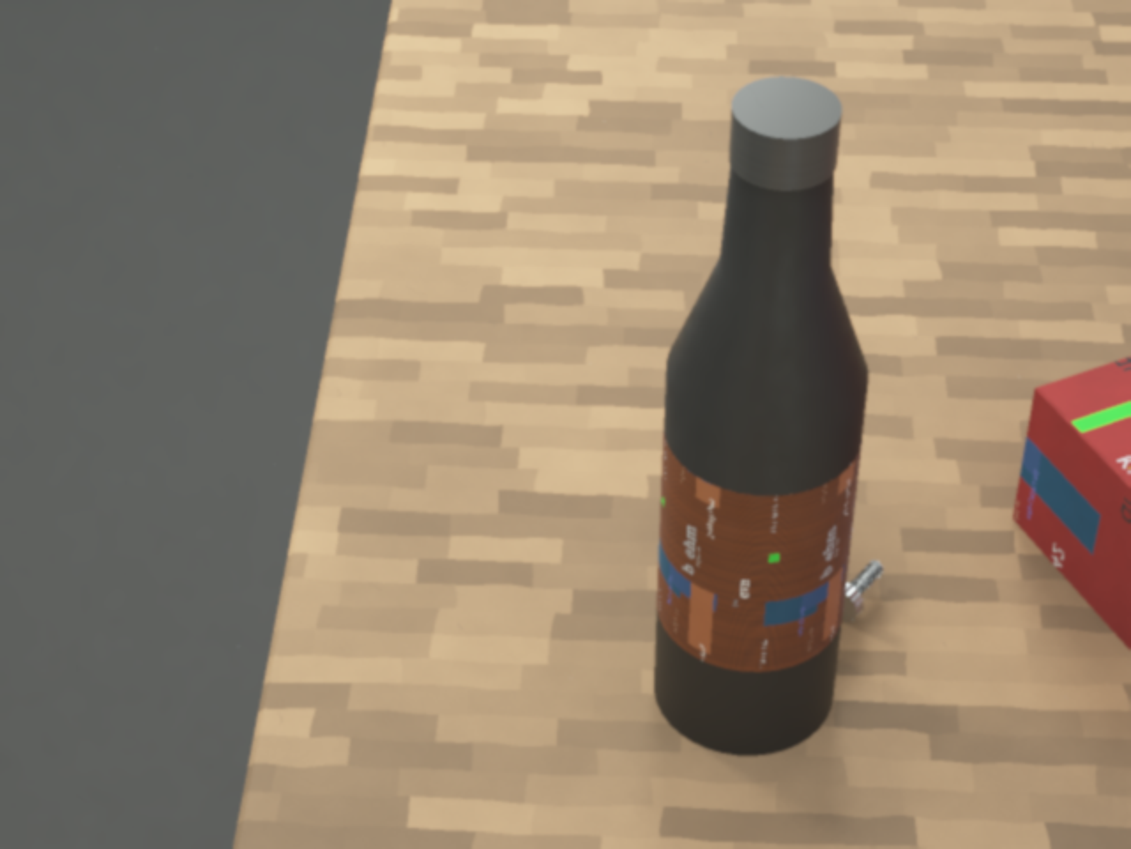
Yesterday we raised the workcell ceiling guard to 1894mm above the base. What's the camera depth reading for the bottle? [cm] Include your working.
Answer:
Actual size ≈ 5.8 cm
Opposite edges: (665, 408), (862, 423)
Apparent size = √((862 − 665)² + (423 − 408)²) = 198 px
Focal length ≈ 2450 px
Distance from the camera = focal length × actual size / apparent size = 2450 × 5.8 / 198 = 71.8 cm
